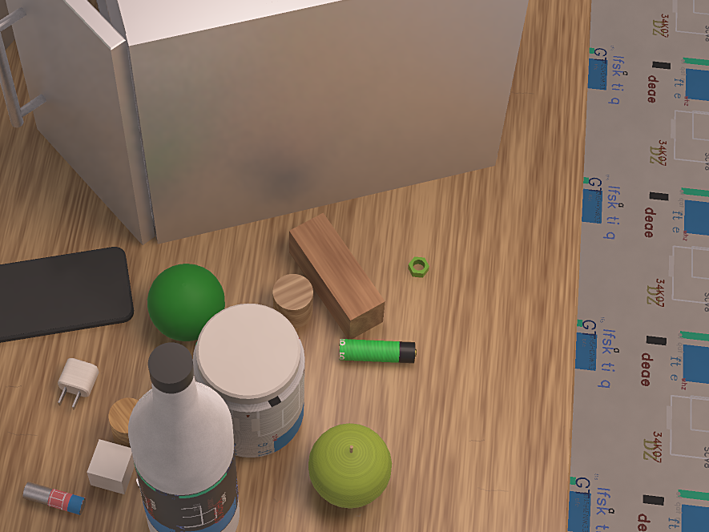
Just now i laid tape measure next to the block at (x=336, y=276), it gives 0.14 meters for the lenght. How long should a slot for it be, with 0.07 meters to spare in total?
0.21 meters

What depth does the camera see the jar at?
1.7 meters

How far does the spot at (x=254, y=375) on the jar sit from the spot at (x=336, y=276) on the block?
0.22 meters

